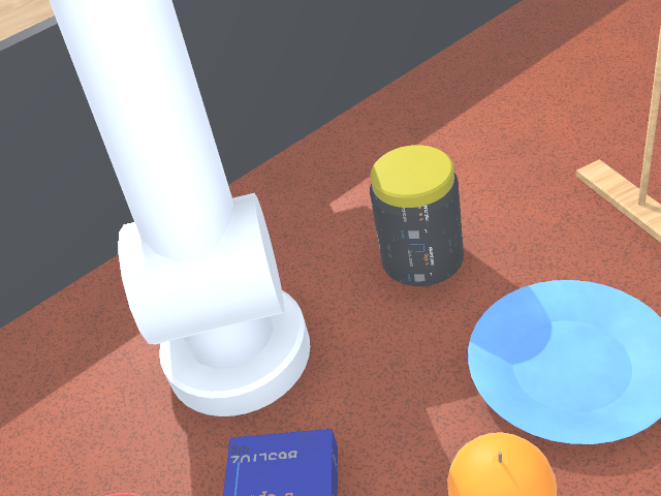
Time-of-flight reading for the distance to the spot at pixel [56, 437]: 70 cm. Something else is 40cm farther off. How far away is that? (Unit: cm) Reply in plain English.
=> Going by the figure you gave, it's 110cm.
